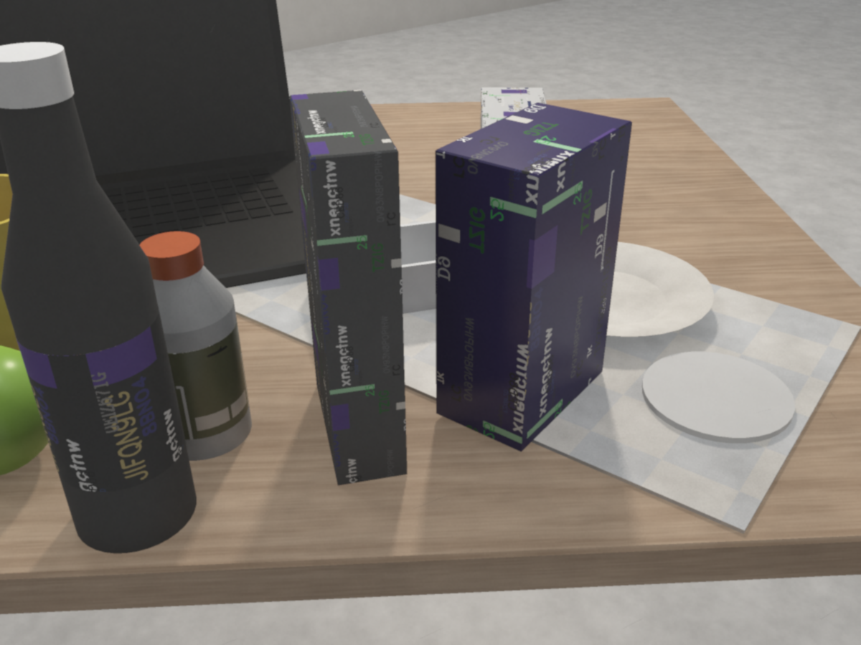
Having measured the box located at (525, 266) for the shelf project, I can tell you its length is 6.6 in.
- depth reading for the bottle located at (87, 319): 12 in
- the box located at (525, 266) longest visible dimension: 6.6 in
